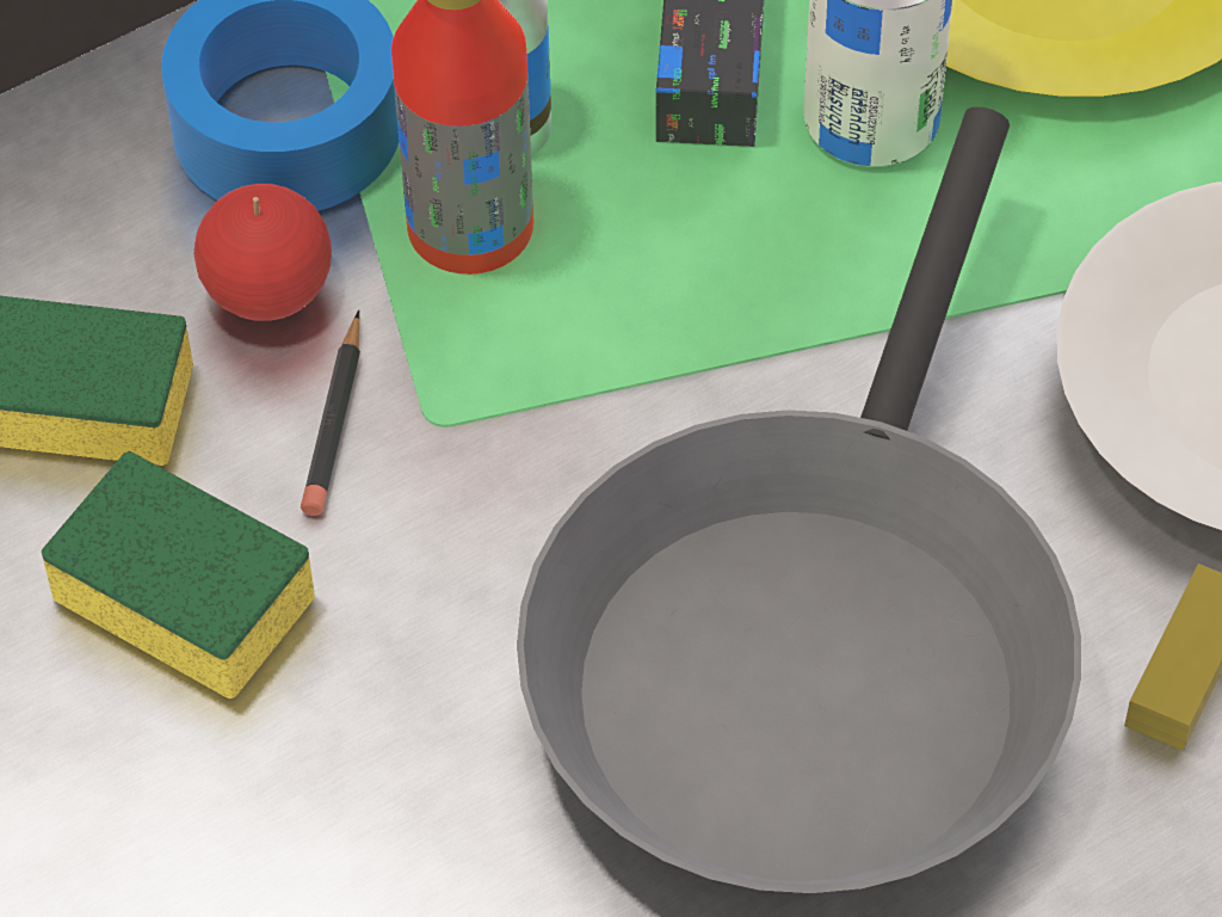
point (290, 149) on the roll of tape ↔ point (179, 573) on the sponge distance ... 0.8 ft
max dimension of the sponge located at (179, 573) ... 0.4 ft
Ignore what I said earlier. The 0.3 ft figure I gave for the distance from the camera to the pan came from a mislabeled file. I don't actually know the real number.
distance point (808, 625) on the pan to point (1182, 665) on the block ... 0.5 ft
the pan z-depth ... 5.3 ft
